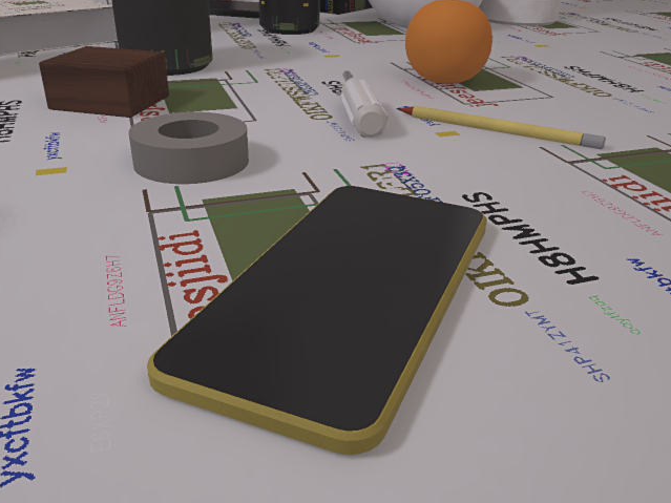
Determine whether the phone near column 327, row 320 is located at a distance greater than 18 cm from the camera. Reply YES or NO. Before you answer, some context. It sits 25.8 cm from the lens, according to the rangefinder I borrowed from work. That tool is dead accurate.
YES
